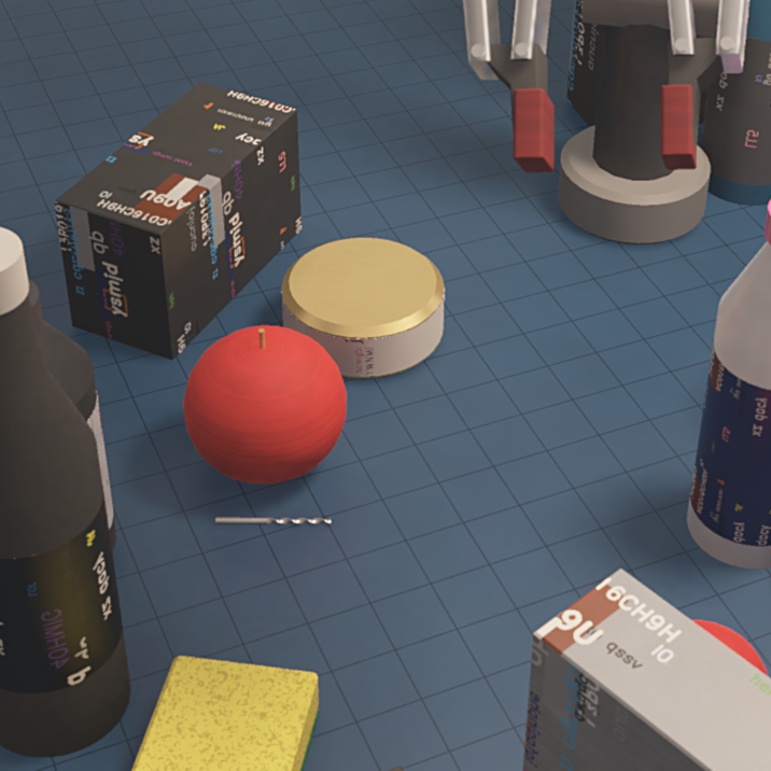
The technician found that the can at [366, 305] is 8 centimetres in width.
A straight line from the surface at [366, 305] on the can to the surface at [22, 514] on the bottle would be 29 centimetres long.
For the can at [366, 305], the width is 8 centimetres.
